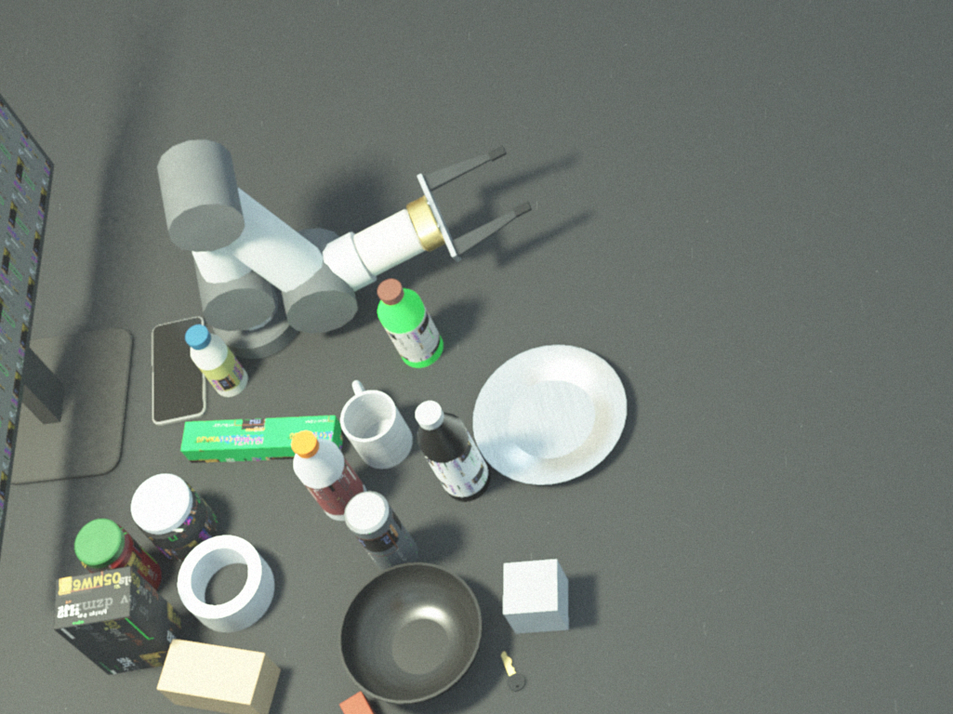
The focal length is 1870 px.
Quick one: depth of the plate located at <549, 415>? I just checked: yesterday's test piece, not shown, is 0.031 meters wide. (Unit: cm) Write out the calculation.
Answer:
Real size ≈ 18.8 cm
Opposite edges: (477, 441), (622, 387)
Size in the image = √((622 − 477)² + (441 − 387)²) = 155 px
Depth = focal length × real size / size in the image = 1870 × 18.8 / 155 = 226.8 cm
